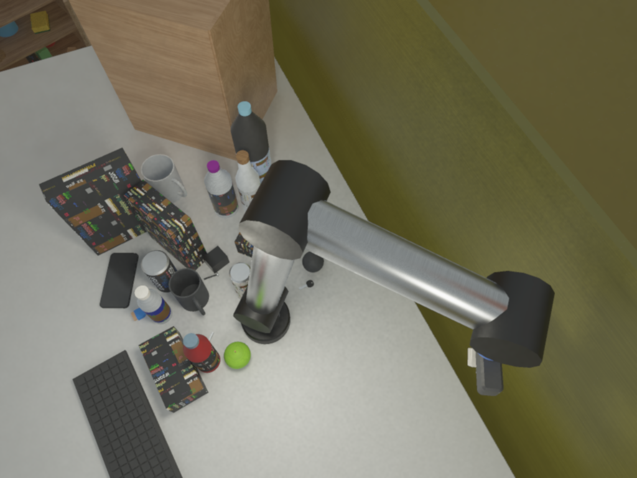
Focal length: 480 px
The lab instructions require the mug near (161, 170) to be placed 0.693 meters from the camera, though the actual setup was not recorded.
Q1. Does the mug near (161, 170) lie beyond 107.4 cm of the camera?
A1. Yep

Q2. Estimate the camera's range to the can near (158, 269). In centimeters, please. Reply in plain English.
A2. Along the camera's viewing axis, the can near (158, 269) is 112.5 cm out.

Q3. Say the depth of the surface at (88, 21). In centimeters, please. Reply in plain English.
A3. The scene depth at the surface at (88, 21) is 111.2 cm.

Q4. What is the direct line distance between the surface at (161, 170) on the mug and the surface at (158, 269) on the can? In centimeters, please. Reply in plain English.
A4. Taking depth into account, the surface at (161, 170) on the mug and the surface at (158, 269) on the can are 34.8 cm apart.

